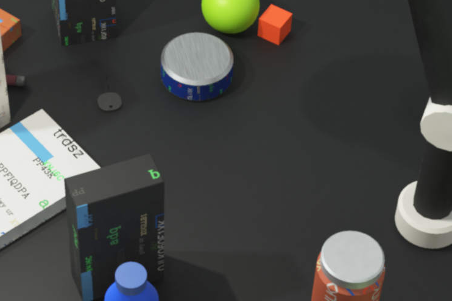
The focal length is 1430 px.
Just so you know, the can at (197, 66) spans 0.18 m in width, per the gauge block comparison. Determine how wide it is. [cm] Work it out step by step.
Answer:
Actual span ≈ 18.0 cm, as given
Answer: 18.0 cm
